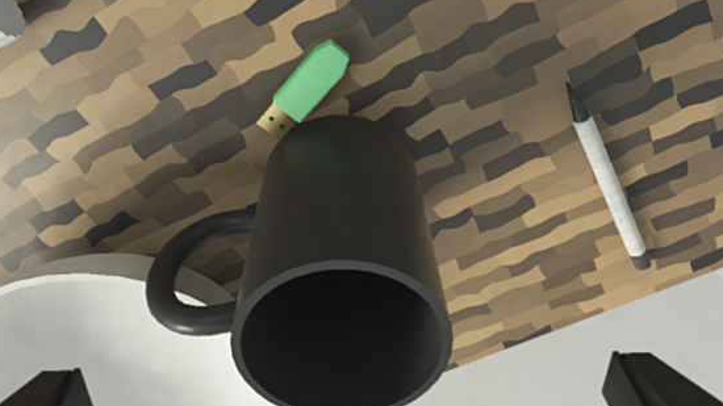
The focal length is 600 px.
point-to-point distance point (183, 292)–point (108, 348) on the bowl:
10.9 cm
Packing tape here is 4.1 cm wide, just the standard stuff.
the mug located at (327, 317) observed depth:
23.3 cm
